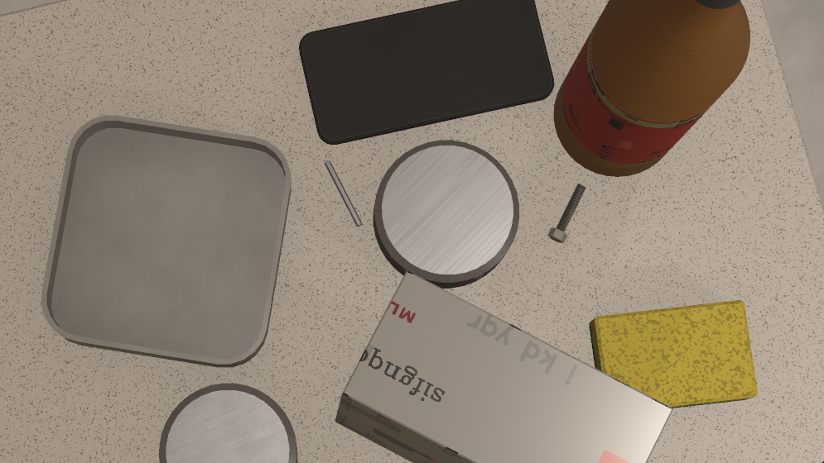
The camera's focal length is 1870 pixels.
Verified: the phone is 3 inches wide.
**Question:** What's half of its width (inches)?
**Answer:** 1.5 inches.

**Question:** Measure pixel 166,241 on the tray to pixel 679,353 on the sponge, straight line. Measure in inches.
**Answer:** 13.2 inches.

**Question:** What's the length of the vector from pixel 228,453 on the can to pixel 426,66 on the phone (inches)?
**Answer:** 12 inches.

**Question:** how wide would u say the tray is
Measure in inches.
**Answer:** 5.8 inches.

